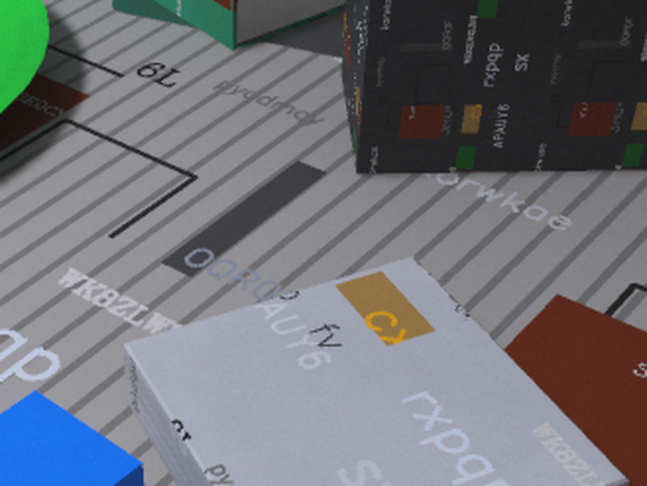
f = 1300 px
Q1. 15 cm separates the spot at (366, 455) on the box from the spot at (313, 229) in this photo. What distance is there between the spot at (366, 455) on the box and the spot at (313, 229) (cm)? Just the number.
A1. 15

